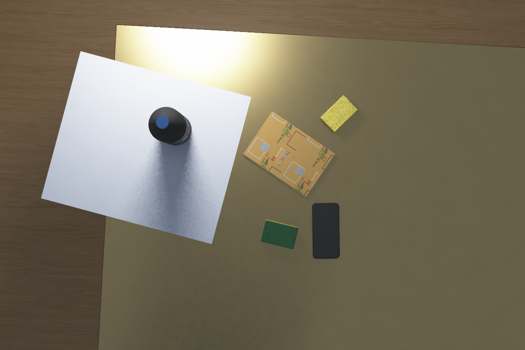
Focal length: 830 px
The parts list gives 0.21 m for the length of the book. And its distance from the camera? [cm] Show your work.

Actual size = 21.0 cm (from the question)
Opposite edges: (257, 132), (320, 175)
Size in the image = √((320 − 257)² + (175 − 132)²) = 76 px
Depth = focal length × actual size ÷ size in the image = 830 × 21.0 ÷ 76 = 229.3 cm
